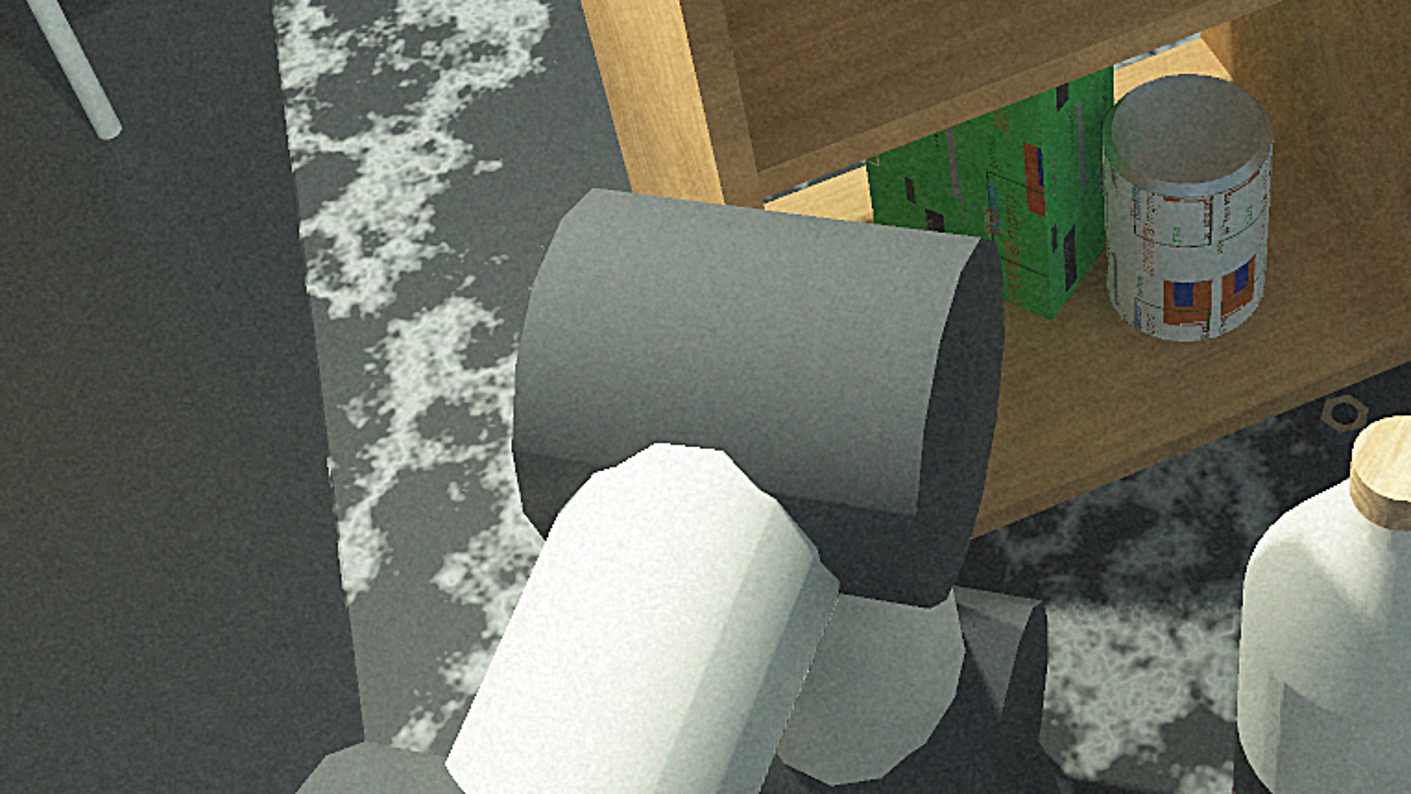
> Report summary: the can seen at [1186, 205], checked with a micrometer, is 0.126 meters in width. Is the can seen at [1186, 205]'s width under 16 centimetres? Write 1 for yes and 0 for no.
1
